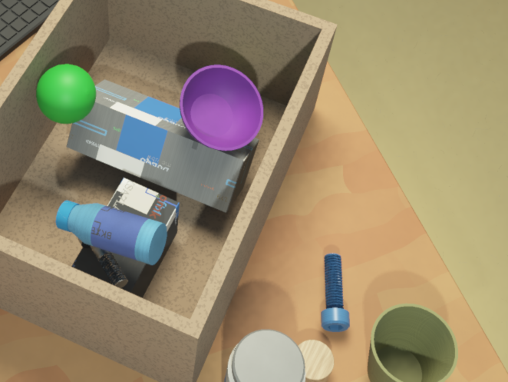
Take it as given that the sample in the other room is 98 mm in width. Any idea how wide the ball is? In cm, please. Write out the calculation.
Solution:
Depth ≈ 100.3 cm
Edges: (36, 93), (95, 93)
Span in the image = 95 - 36 = 59 px
Focal length ≈ 920 px
Actual span = depth × span in the image / focal length = 100.3 × 59 / 920 = 6.4 cm
